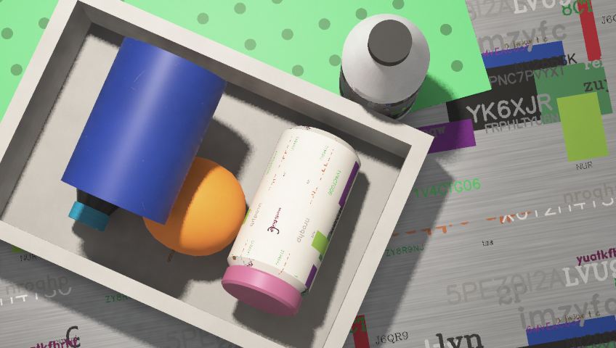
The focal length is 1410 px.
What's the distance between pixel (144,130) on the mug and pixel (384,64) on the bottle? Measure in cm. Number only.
17.1
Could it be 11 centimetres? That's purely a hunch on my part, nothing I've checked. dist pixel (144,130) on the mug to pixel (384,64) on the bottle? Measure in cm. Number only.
17.1
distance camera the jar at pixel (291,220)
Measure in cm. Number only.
103.7
